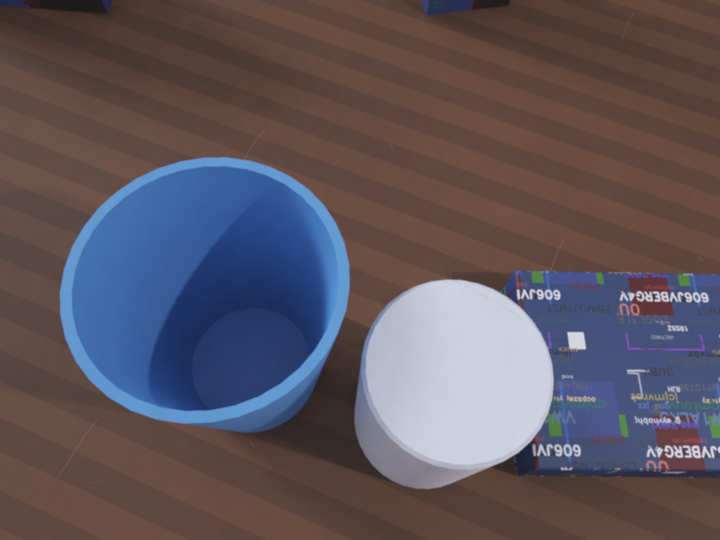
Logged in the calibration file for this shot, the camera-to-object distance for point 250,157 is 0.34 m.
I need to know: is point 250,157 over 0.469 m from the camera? No
